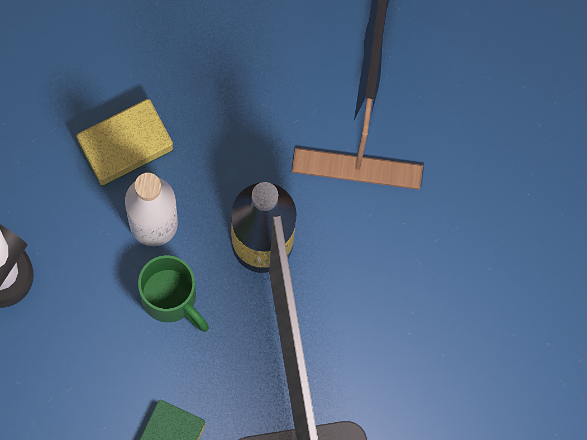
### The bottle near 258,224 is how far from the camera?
about 3.15 meters

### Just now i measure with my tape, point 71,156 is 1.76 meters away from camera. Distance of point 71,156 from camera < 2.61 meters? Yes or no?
yes

